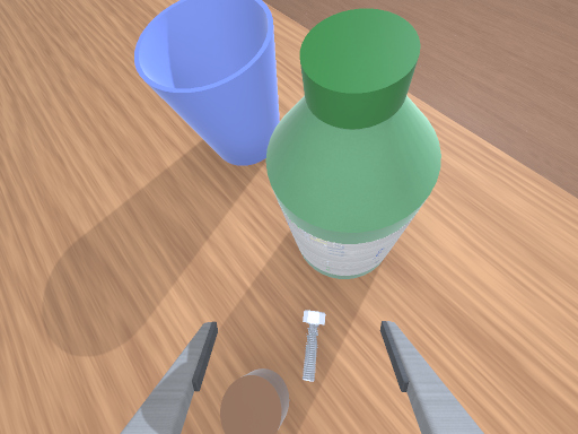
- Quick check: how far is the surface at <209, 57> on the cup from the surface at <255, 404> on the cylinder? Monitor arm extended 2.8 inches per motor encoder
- around 9.4 inches
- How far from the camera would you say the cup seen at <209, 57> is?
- around 8.5 inches
